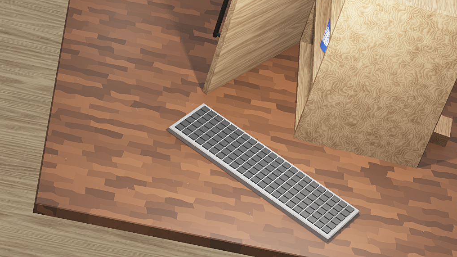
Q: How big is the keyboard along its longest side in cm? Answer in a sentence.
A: It's about 43 cm long.
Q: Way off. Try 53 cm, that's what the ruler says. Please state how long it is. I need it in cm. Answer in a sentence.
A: The answer is 53 cm.
